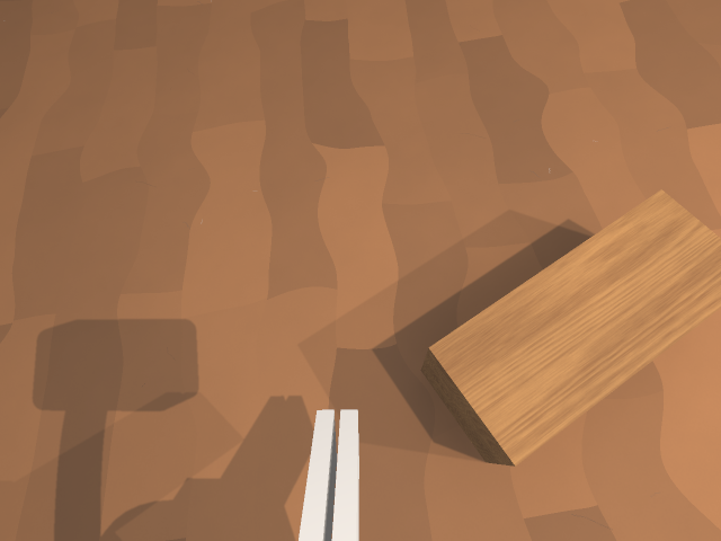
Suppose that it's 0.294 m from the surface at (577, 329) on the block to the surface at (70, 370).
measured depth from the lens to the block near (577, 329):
0.186 m
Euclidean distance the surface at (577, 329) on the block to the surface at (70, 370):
0.294 m
